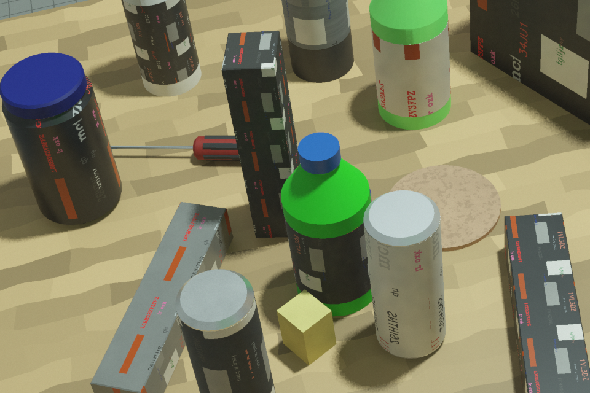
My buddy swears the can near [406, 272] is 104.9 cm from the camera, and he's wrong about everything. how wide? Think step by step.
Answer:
Depth ≈ 88.8 cm
Edge pixels: (369, 276), (443, 272)
Span in the image = √((443 - 369)² + (276 - 272)²) = 74 px
Focal length ≈ 1250 px
Actual span = depth · span in the image / focal length = 88.8 · 74 / 1250 = 5.3 cm
